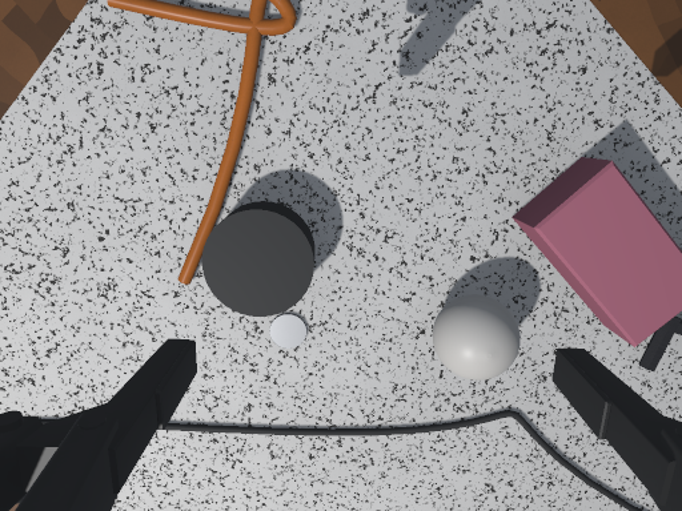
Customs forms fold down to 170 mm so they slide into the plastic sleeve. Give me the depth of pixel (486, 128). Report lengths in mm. 244 mm, roughly.
